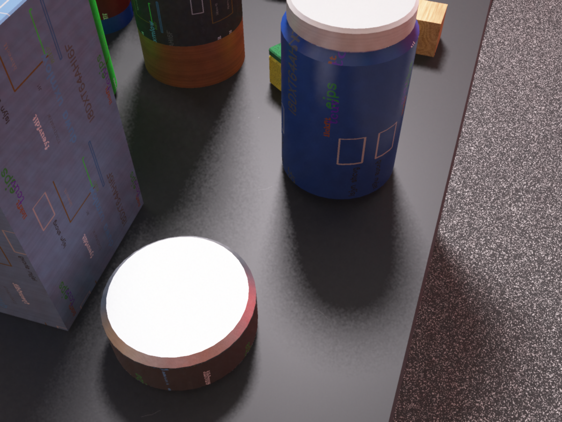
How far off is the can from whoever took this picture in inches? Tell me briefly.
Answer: That's 12.5 inches.
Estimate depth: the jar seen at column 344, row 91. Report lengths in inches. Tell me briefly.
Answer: The camera is 13.4 inches from the jar seen at column 344, row 91.
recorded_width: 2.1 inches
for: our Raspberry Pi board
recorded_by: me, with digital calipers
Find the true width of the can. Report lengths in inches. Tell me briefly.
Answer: It measures about 3.2 inches.
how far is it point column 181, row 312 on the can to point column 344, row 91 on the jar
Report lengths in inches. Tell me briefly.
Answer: Somewhere around 6 inches.
